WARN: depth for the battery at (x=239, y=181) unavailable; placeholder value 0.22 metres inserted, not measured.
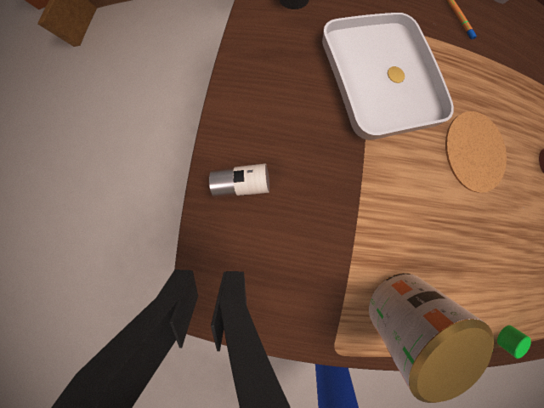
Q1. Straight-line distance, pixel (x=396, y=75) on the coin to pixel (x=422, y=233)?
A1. Approx. 0.161 metres

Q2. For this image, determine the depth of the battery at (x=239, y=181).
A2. Approx. 0.227 metres

